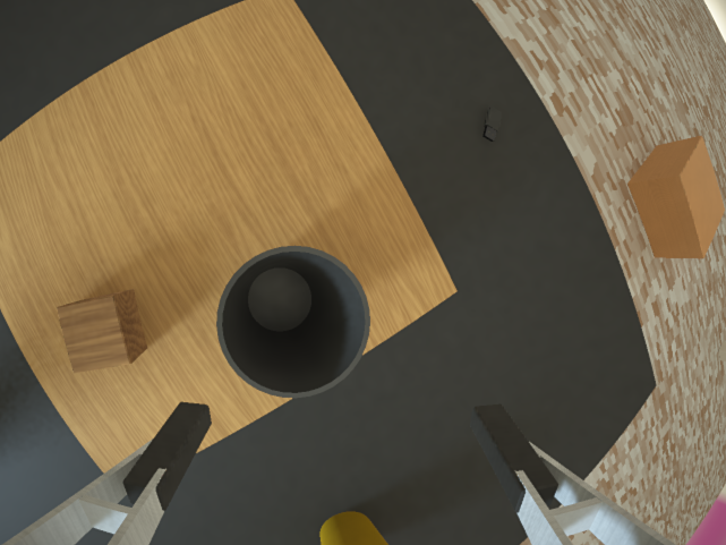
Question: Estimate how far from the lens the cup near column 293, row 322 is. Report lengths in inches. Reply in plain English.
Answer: I'd estimate 12.1 in.

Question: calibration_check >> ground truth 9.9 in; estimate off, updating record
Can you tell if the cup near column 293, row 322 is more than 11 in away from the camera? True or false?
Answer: False.

